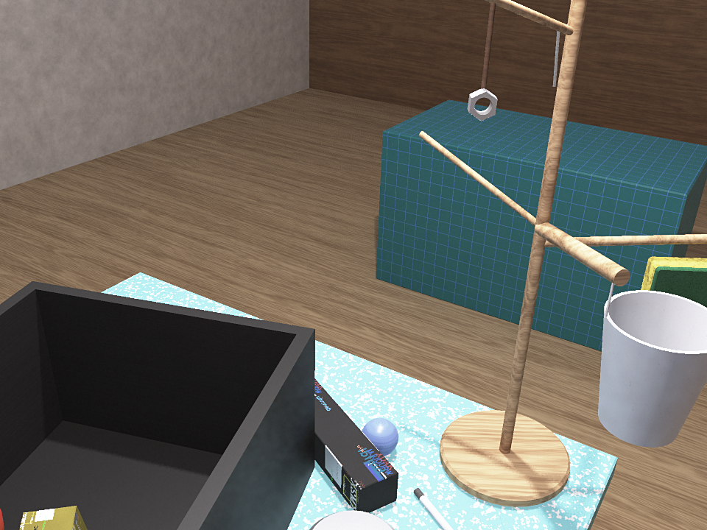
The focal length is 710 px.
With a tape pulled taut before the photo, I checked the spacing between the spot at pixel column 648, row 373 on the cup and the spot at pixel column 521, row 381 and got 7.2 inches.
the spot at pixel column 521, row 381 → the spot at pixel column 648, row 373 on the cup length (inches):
7.2
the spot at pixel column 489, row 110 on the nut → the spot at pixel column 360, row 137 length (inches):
131.2
